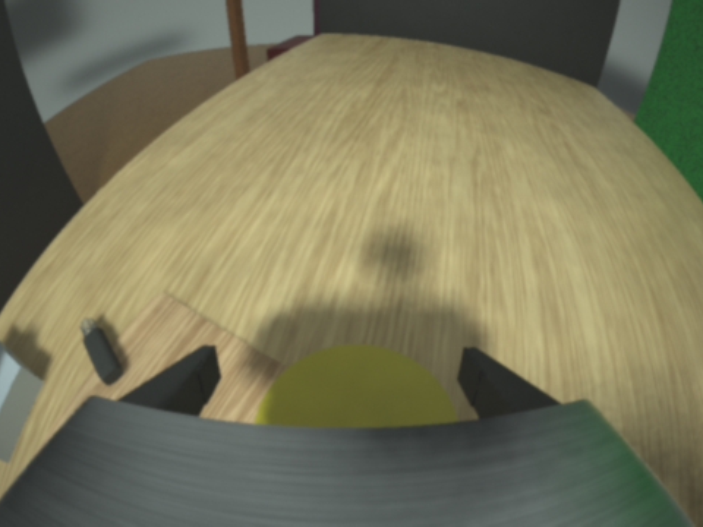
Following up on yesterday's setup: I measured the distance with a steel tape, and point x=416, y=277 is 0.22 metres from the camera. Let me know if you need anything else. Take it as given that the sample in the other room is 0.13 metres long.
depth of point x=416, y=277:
0.22 metres.
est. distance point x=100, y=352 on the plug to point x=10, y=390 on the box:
0.08 metres.
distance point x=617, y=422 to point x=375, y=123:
0.39 metres.
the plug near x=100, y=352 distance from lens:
0.16 metres.
